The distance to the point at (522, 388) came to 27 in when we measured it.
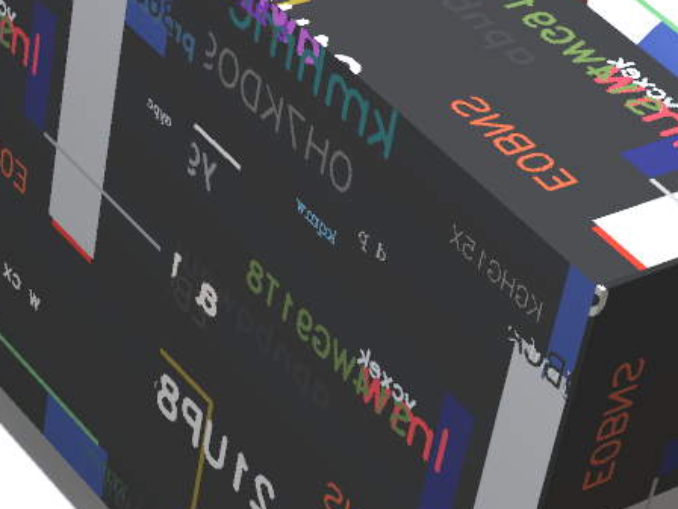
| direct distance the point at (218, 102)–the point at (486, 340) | 4.6 in. |
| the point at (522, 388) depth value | 27 in. |
